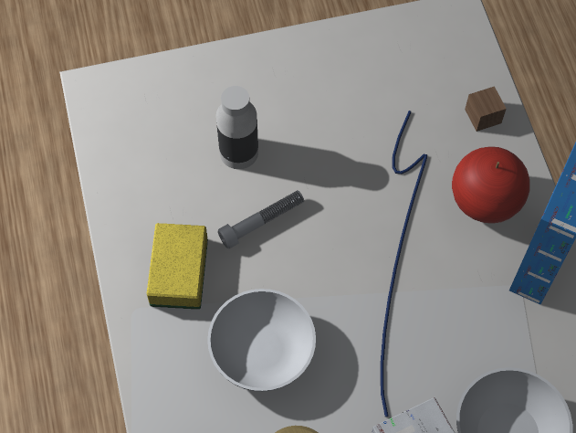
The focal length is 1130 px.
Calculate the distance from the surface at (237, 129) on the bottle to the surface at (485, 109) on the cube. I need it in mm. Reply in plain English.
The distance is about 289 millimetres.
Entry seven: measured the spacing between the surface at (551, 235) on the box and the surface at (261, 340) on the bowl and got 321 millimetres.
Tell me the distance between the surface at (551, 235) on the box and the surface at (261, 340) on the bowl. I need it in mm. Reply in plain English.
You said it's 321 millimetres.
